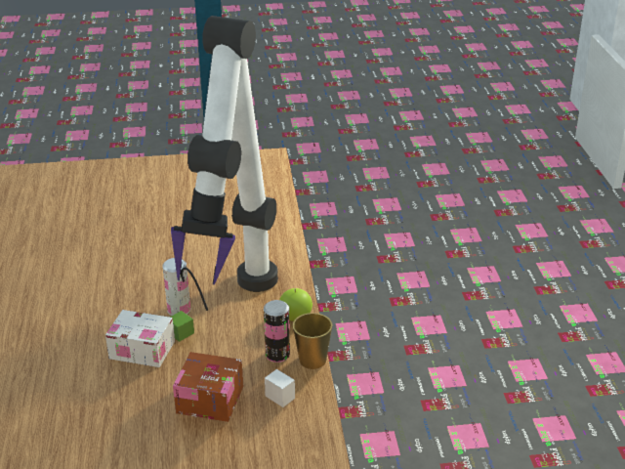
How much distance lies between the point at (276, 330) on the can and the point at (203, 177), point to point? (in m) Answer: approx. 0.37 metres
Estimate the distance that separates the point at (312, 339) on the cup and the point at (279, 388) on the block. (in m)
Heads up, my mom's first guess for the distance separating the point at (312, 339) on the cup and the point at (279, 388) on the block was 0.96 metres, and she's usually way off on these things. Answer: approx. 0.13 metres
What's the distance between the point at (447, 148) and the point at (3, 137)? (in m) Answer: approx. 2.22 metres
